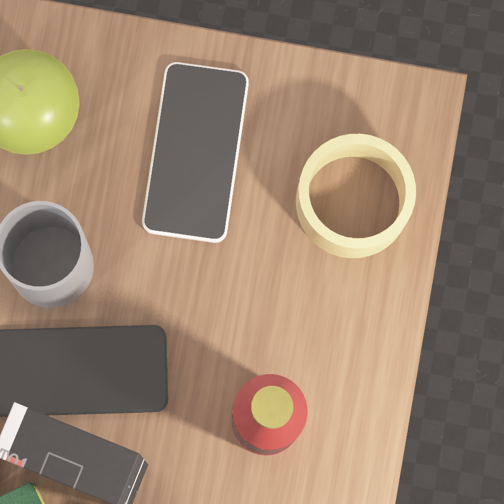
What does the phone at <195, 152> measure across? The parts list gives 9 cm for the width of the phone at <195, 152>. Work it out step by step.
Real span = 9.0 cm (as stated)
So the width is 9.0 cm.
